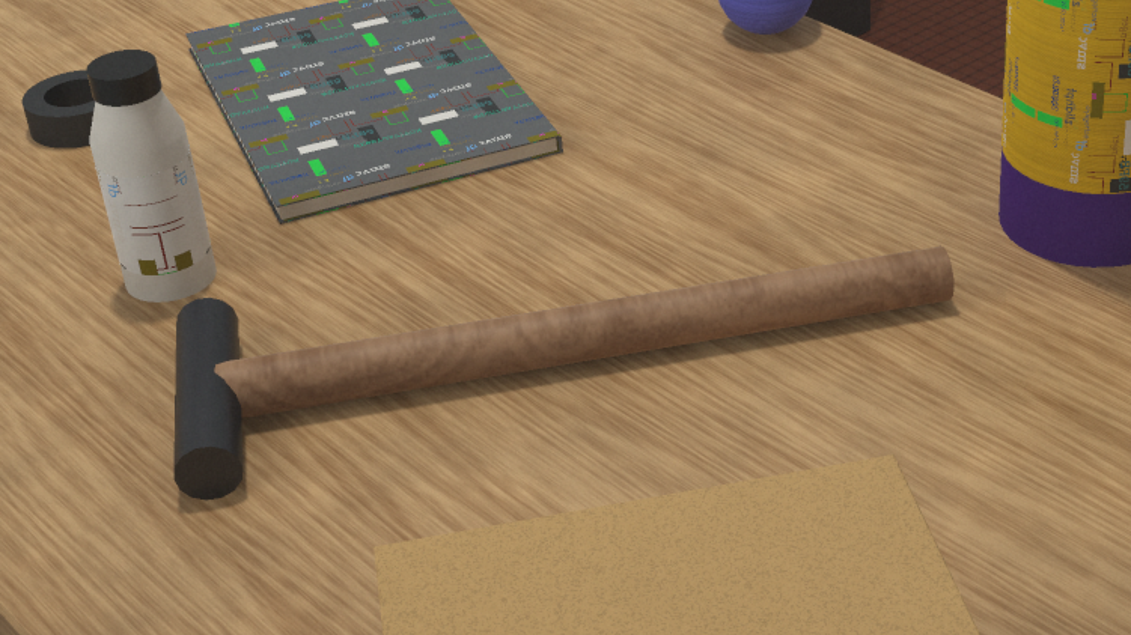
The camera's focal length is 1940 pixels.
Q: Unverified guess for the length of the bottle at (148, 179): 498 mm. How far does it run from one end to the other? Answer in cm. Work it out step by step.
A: Distance from the camera: about 88.0 cm
Edge pixels: (118, 52), (175, 298)
Size in pixels = sqrt((175 - 118)^2 + (298 - 52)^2) = 253 px
True size = distance from the camera * size in pixels / focal length = 88.0 * 253 / 1940 = 11.5 cm
